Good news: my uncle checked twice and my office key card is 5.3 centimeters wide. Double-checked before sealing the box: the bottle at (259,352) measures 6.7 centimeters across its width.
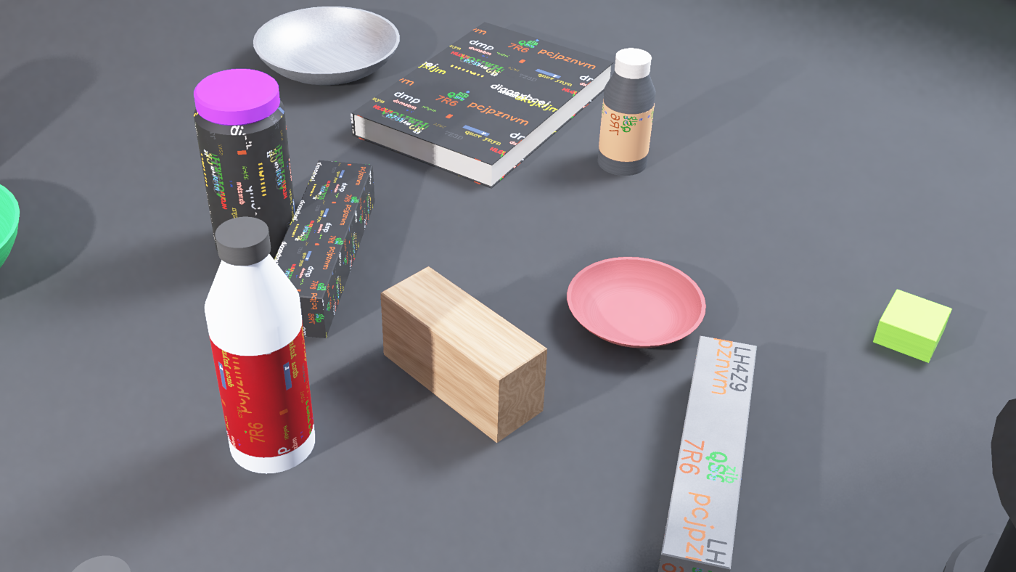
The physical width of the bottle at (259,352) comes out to 6.7 centimeters.
